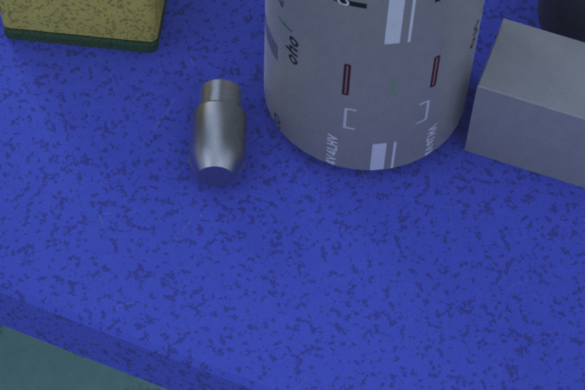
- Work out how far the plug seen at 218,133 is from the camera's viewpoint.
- 23.2 inches
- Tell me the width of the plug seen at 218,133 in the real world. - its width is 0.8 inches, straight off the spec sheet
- 0.8 inches
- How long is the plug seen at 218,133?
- 1.6 inches
